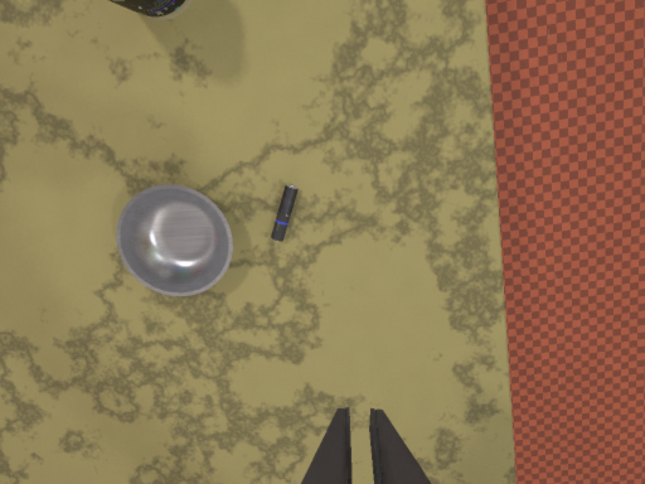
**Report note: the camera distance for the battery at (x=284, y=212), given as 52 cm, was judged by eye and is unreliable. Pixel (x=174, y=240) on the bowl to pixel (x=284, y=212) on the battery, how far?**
About 9.3 cm.

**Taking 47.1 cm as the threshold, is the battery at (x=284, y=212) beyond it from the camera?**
no

